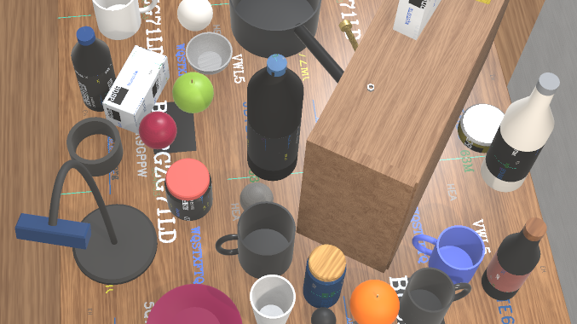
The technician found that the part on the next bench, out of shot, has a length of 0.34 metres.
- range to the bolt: 1.84 metres
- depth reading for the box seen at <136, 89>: 1.72 metres
